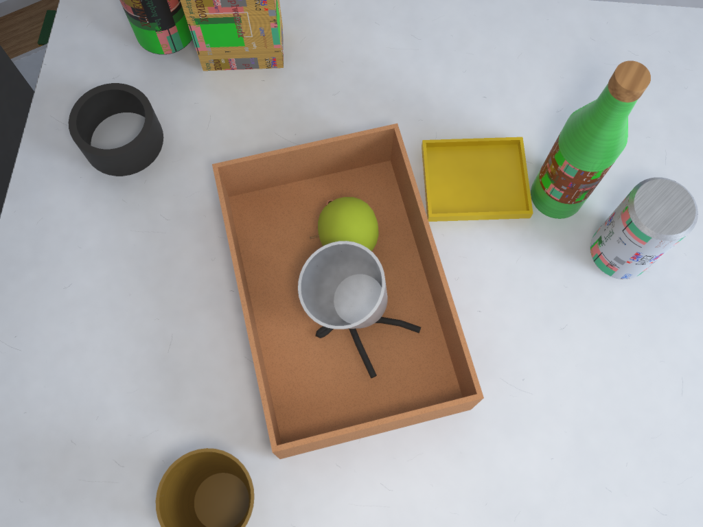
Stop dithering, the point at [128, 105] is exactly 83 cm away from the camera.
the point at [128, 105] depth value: 83 cm
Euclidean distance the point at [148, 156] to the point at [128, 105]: 7 cm
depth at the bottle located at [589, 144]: 66 cm
